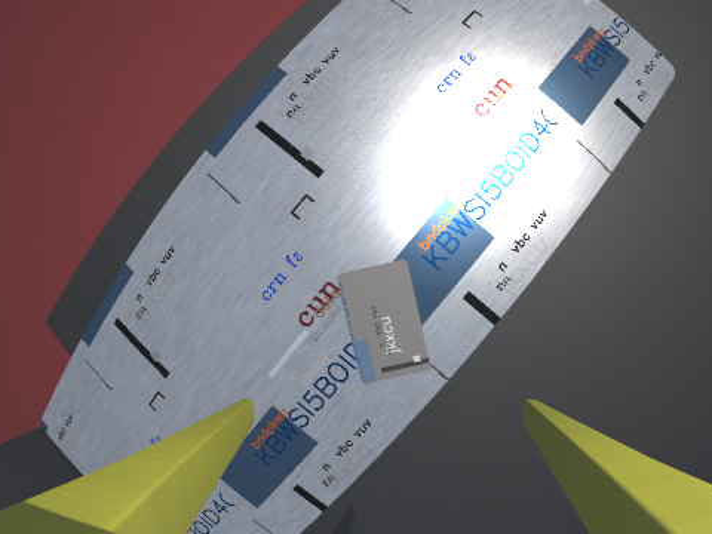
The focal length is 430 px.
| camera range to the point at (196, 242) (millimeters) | 338 |
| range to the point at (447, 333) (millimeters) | 317 |
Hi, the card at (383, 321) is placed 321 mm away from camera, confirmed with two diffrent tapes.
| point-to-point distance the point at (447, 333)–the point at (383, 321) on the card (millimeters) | 49 |
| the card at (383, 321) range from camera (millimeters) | 321 |
